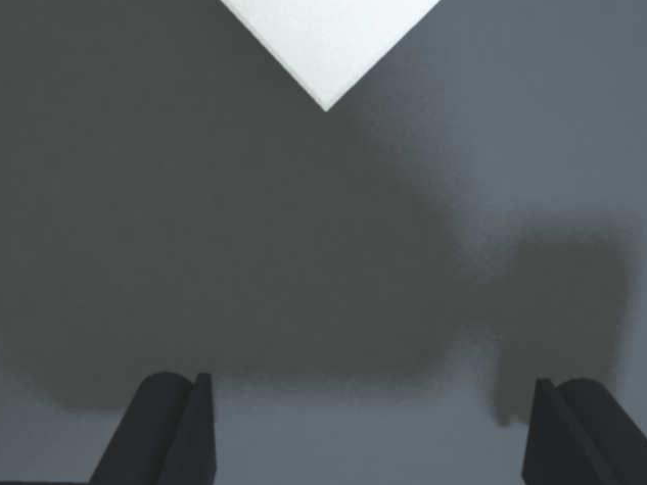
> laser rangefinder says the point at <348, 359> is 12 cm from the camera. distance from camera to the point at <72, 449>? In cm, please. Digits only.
12.7
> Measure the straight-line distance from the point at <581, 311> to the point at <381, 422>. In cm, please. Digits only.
4.8
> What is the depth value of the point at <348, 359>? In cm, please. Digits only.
12
